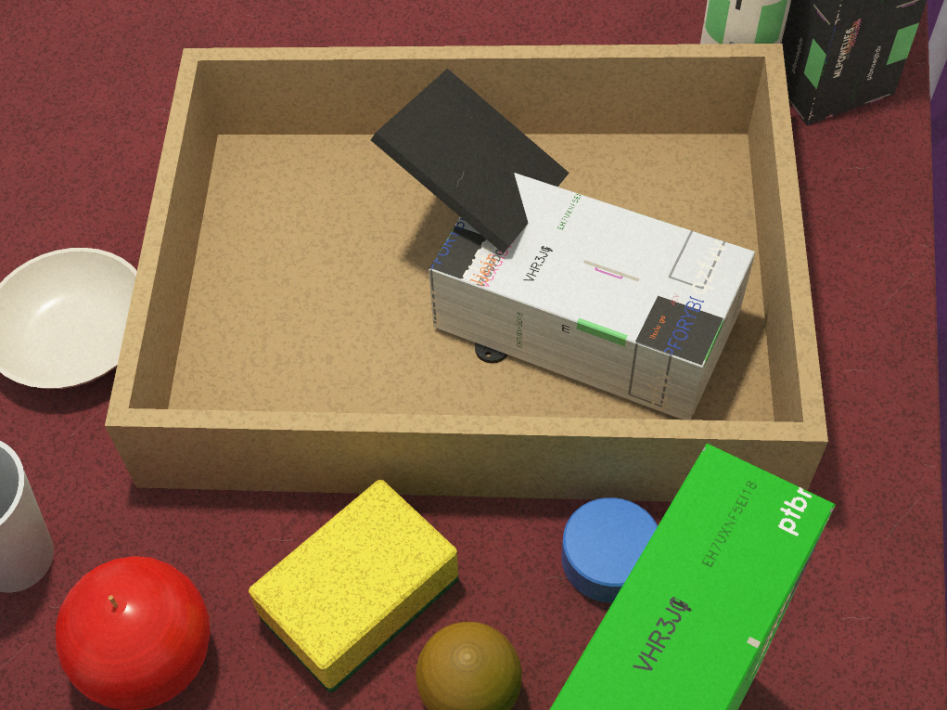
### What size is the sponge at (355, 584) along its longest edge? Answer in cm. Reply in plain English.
The overall length of the sponge at (355, 584) works out to 10.4 centimetres.

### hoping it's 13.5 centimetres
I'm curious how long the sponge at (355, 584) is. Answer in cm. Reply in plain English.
The longest visible dimension of the sponge at (355, 584) is 10.4 centimetres.

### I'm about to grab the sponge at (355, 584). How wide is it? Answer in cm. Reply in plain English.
The span of the sponge at (355, 584) from edge to edge is 7.3 centimetres.

